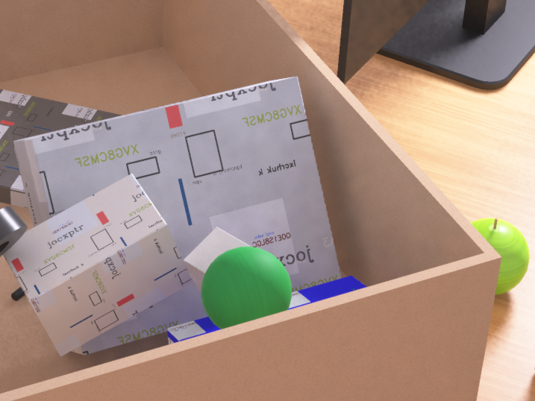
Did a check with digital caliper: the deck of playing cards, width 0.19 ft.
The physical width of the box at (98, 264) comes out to 0.4 ft.
